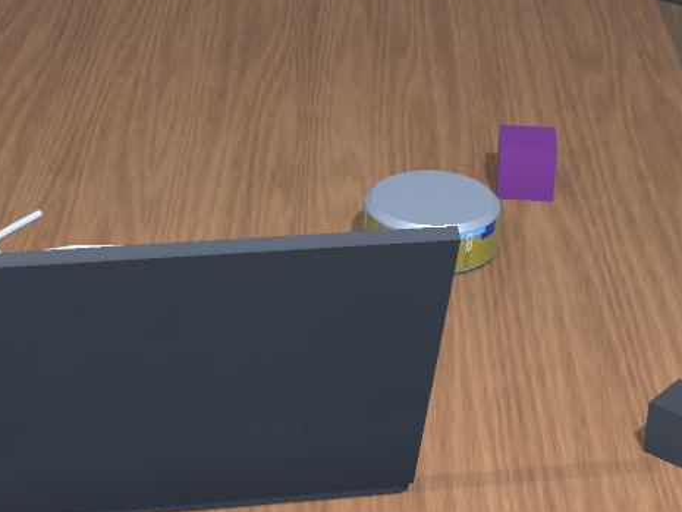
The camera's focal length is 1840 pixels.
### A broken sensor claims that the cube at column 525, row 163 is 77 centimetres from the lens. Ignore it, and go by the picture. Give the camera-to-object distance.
121.1 centimetres.

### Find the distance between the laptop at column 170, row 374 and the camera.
82.7 centimetres.

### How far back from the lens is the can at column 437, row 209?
113.2 centimetres.

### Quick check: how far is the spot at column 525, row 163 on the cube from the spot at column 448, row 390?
24.6 centimetres.

